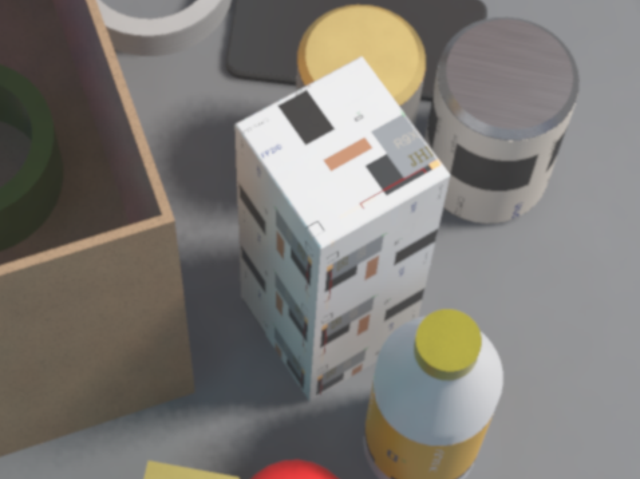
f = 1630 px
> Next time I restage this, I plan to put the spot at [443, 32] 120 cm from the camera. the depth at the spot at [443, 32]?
about 97.5 cm
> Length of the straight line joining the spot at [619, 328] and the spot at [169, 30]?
about 31 cm
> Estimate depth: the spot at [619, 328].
about 90.9 cm
